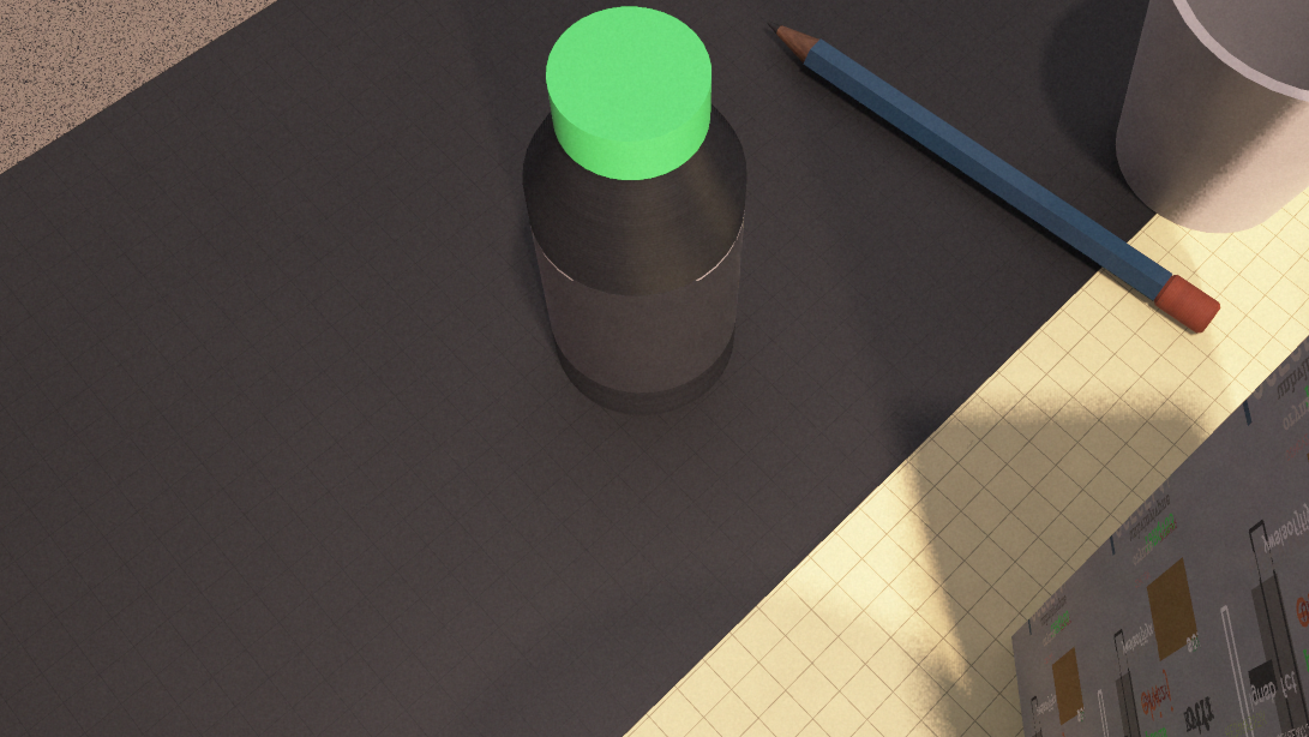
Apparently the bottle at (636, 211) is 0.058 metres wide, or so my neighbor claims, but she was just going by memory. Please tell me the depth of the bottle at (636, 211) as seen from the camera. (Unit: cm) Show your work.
True size ~ 4.3 cm
Edge pixels: (526, 203), (743, 218)
Size in the image = sqrt((743 - 526)**2 + (218 - 203)**2) = 218 px
Focal length ~ 1330 px
Depth = focal length * true size / size in the image = 1330 * 4.3 / 218 = 26.2 cm
